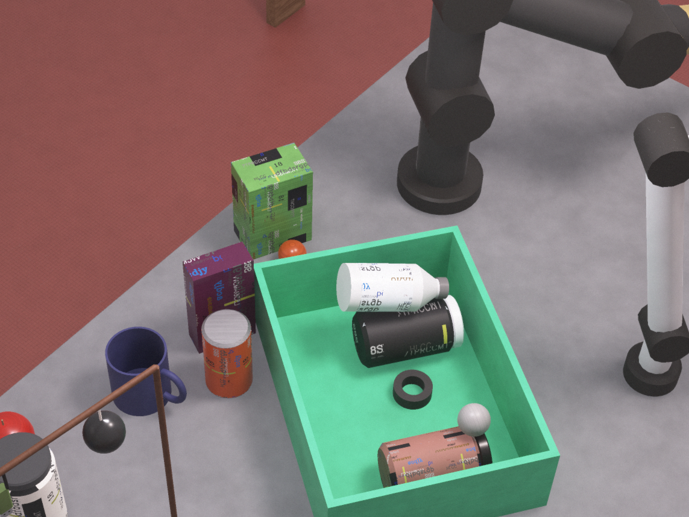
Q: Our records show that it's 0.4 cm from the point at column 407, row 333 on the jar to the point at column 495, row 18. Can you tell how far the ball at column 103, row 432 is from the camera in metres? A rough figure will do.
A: 1.3 m
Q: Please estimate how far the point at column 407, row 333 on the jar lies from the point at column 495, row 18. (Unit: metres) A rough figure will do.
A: It looks closer to 0.4 m, so I'd double-check that 0.4 cm.
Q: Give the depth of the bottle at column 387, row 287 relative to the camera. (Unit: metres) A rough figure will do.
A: 1.8 m
